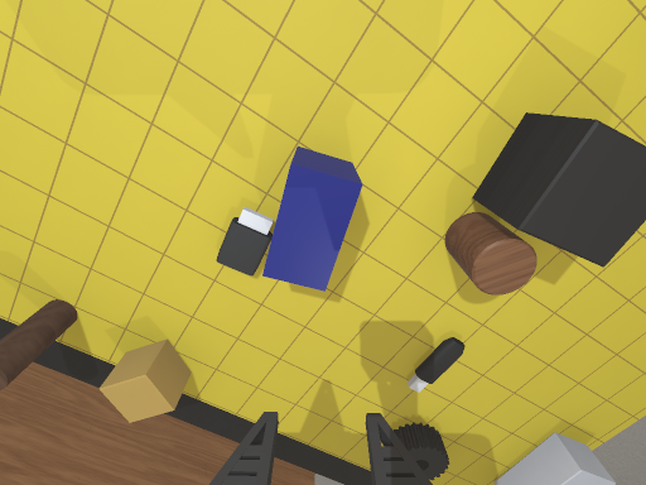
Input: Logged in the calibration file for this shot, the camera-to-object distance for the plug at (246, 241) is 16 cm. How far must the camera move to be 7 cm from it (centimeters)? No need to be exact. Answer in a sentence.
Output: That would be 9 cm.
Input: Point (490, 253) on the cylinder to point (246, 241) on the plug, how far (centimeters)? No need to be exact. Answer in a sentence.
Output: Measured point to point, point (490, 253) on the cylinder and point (246, 241) on the plug are 11 cm apart.
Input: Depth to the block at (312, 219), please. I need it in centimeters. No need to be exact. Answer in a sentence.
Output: The distance from the camera to the block at (312, 219) is 12 cm.
